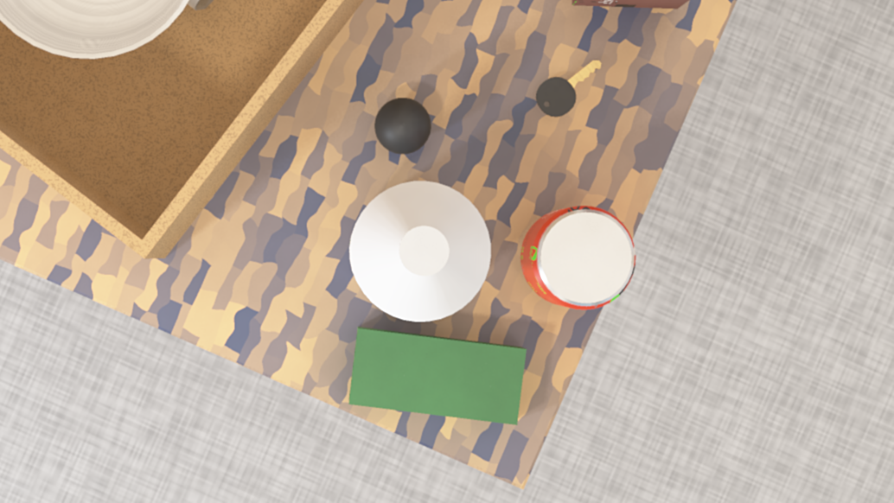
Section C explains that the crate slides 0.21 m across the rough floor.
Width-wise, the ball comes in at 0.04 m.
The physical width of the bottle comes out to 0.09 m.
